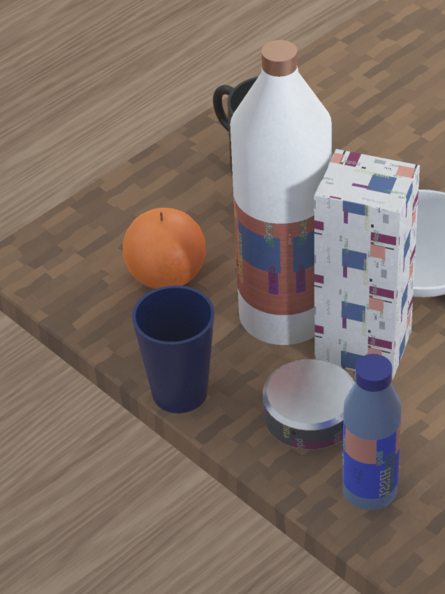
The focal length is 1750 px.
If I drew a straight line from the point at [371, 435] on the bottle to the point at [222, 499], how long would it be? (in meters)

1.04

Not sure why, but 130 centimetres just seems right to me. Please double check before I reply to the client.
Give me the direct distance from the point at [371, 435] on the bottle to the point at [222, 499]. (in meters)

1.04

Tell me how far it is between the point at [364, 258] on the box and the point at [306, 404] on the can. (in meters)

0.14

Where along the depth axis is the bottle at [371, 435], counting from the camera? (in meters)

1.44

